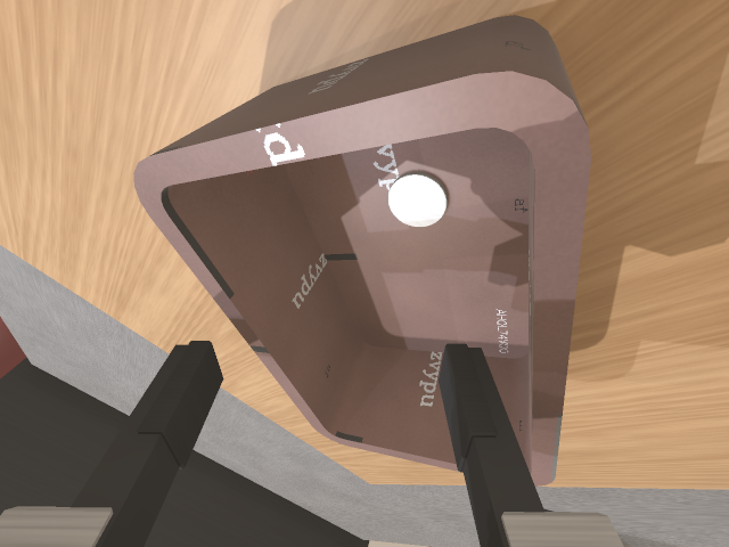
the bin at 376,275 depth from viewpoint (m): 0.139
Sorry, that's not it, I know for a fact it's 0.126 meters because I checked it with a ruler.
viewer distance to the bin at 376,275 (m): 0.126
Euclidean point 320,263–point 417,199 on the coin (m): 0.046
